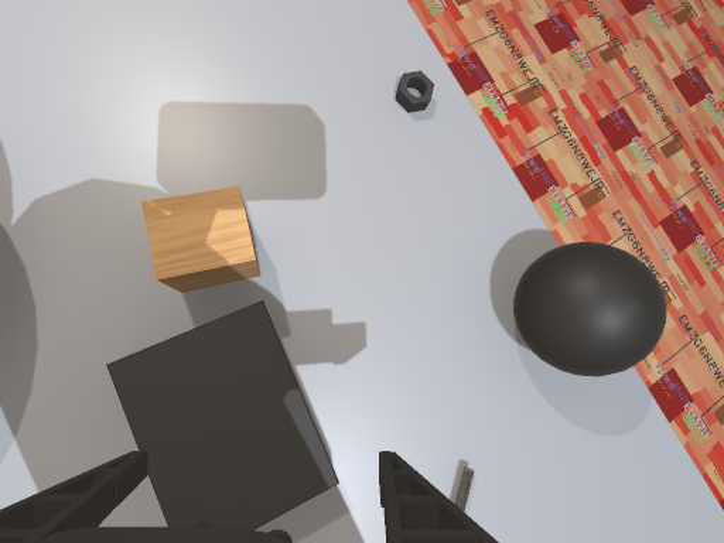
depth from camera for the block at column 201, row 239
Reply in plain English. The depth is 166 millimetres.
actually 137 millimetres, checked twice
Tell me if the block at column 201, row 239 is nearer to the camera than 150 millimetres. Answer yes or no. Yes.
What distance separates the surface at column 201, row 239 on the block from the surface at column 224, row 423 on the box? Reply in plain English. I get 65 millimetres.
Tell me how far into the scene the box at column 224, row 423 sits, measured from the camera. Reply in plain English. 144 millimetres from the camera.
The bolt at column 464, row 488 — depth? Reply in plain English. The camera is 169 millimetres from the bolt at column 464, row 488.
